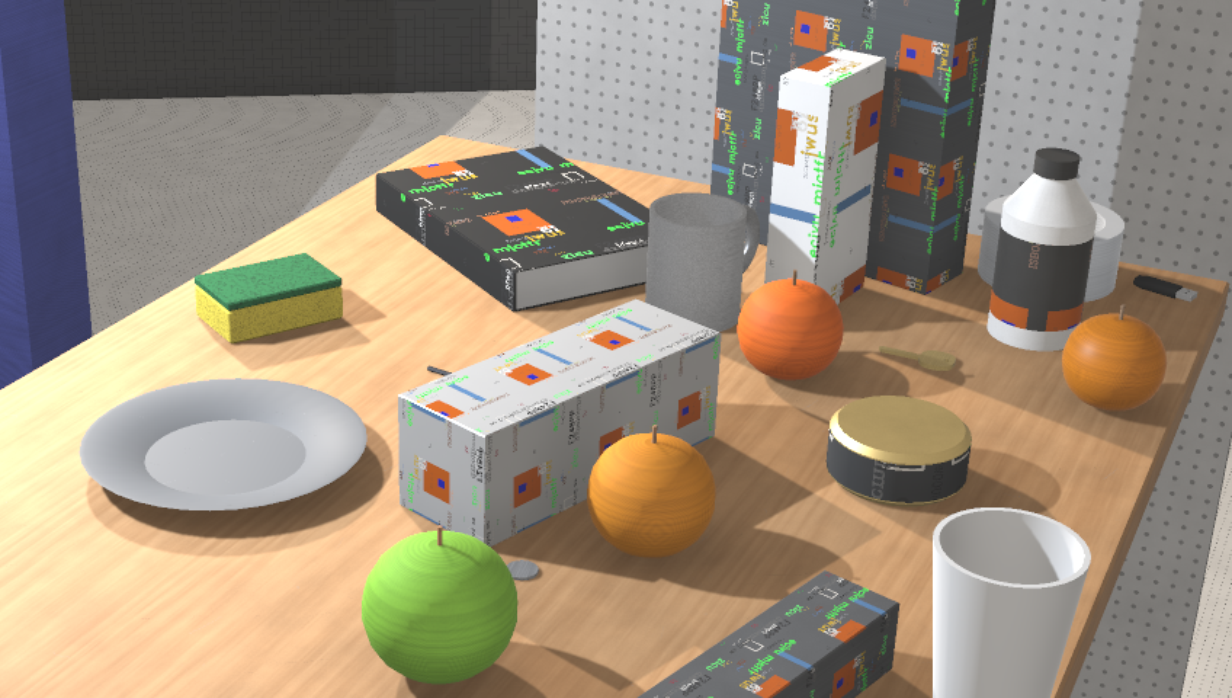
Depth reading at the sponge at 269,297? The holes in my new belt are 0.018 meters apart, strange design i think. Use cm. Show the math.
True size ~ 10.2 cm
Edges: (196, 313), (341, 282)
Size in the image = sqrt((341 - 196)**2 + (313 - 282)**2) = 148 px
Focal length ~ 1920 px
Distance = focal length * true size / size in the image = 1920 * 10.2 / 148 = 132.3 cm
